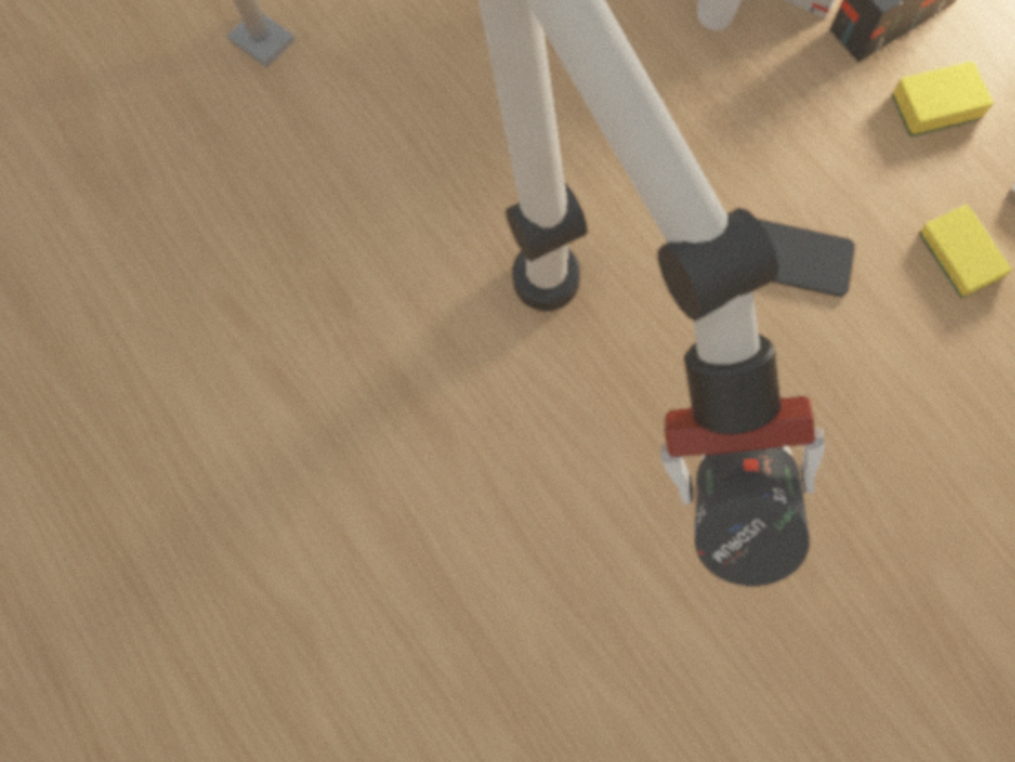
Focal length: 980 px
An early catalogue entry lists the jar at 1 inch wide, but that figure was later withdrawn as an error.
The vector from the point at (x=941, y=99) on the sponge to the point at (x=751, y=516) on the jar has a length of 28.6 inches.
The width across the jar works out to 3.3 inches.
